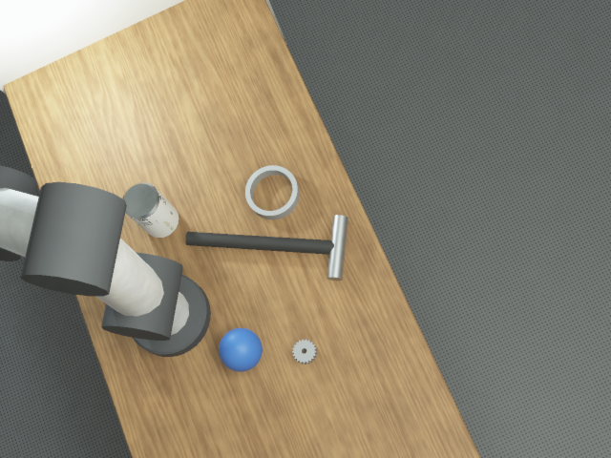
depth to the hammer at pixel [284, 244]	1692 mm
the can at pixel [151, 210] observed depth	1646 mm
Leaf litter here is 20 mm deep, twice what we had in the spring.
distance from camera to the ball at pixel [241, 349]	1604 mm
